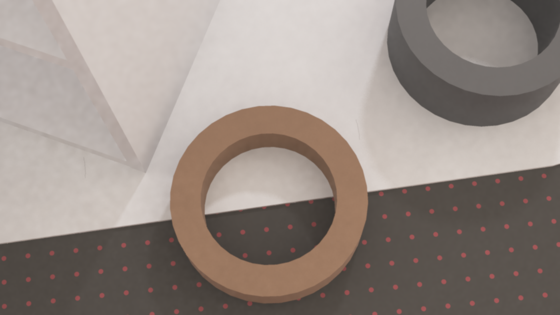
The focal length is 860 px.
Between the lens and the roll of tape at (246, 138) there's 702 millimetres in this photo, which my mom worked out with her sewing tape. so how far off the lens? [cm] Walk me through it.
Distance ≈ 70.2 cm (given)
No estimate is needed, so the answer is 70.2 cm.
